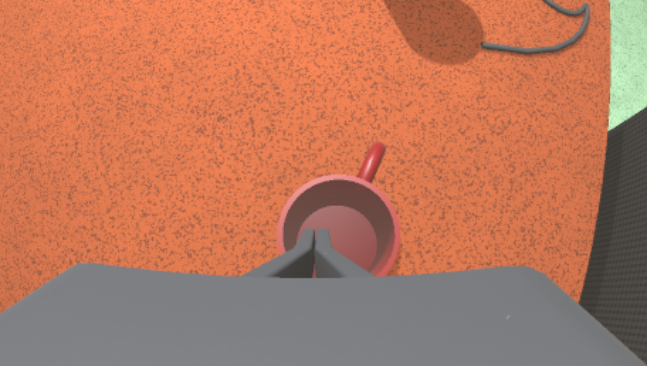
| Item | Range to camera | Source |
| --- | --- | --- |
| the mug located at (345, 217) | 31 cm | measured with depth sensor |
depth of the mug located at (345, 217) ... 31 cm
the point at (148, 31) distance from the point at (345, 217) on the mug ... 26.4 cm
